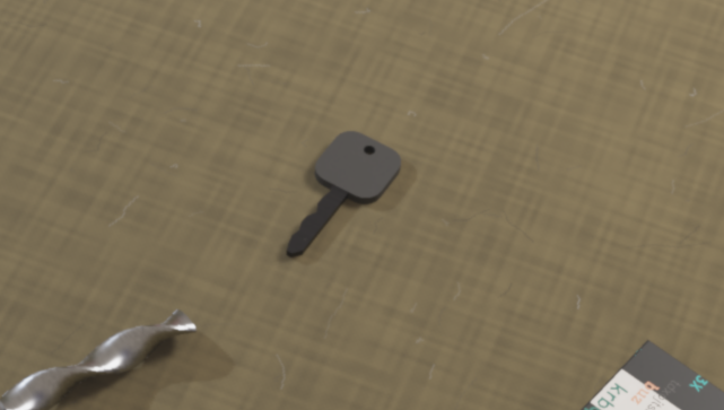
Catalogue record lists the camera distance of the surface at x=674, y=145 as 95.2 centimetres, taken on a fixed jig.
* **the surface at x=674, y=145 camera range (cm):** 95.2
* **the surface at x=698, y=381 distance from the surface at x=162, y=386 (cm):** 19.8
